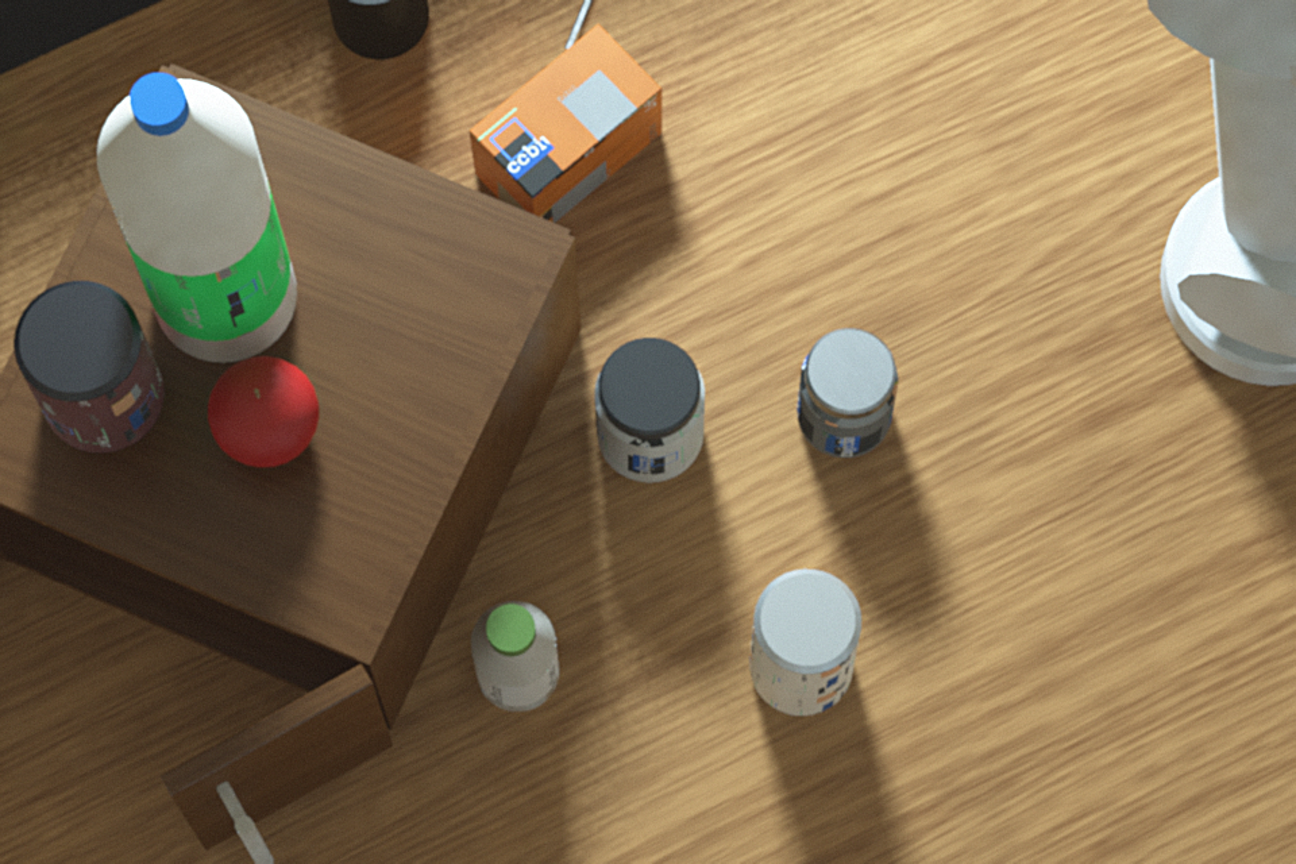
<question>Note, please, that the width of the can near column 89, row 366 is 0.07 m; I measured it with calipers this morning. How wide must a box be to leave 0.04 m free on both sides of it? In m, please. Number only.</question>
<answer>0.15</answer>
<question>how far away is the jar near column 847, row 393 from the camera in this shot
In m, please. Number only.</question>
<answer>2.27</answer>
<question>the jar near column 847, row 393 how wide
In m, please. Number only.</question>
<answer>0.06</answer>
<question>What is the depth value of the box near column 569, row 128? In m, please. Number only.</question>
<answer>2.34</answer>
